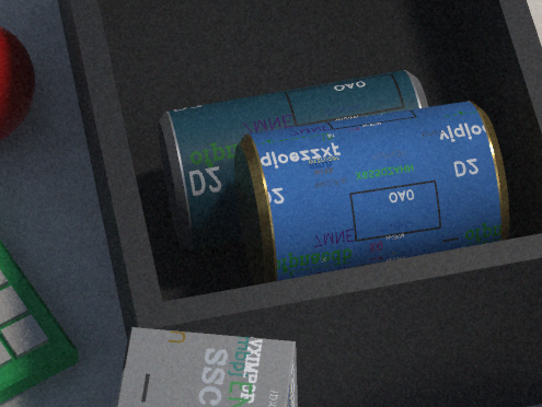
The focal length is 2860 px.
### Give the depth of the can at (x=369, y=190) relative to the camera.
~1233 mm.

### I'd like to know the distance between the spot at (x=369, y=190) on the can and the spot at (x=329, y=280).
~57 mm.

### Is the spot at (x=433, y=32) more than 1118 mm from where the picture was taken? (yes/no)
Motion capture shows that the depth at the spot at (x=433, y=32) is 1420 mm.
Yes.

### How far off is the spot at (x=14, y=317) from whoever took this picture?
~1312 mm.

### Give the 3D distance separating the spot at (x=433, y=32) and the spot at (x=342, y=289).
~263 mm.

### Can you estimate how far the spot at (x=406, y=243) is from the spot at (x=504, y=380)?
~83 mm.

